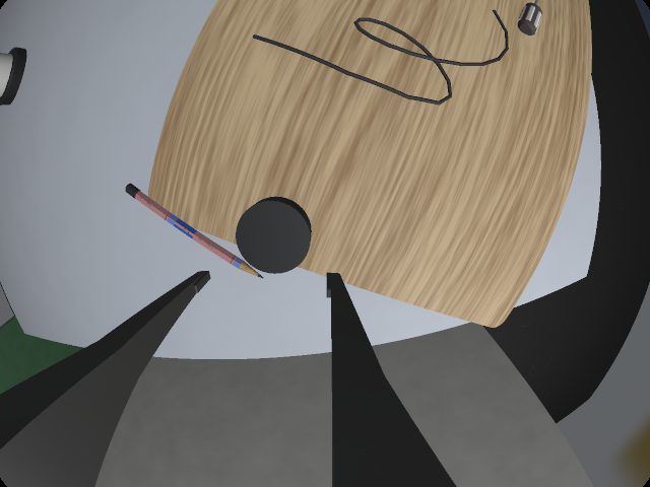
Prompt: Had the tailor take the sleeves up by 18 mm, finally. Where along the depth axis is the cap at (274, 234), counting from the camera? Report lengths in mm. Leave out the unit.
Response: 152

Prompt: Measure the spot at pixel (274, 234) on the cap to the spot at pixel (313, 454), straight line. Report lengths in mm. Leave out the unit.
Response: 391

